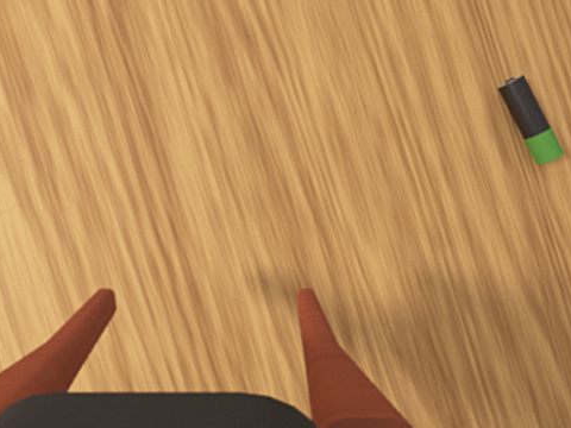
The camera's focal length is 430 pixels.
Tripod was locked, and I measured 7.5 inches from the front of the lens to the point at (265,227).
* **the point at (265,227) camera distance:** 7.5 inches
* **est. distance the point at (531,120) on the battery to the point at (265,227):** 5.5 inches
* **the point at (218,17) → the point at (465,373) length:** 8 inches
